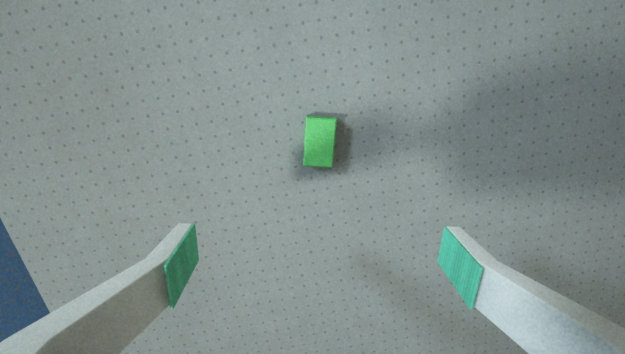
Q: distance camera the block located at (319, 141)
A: Its depth is about 0.19 meters.
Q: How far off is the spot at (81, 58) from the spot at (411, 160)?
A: approx 0.21 meters
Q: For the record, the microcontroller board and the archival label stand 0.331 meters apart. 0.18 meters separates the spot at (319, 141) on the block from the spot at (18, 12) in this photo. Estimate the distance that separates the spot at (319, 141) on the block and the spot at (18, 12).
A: It's 0.18 meters.
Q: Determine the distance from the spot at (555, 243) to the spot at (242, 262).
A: It comes to 0.232 meters.
